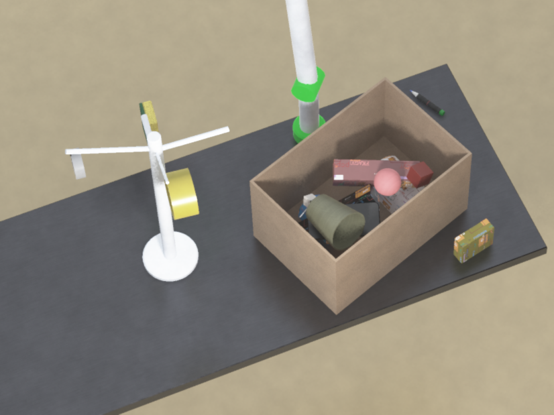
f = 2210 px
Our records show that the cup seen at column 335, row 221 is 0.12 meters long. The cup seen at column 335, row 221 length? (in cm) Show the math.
Actual size ~ 12.0 cm (as stated)
So the length is 12.0 cm.
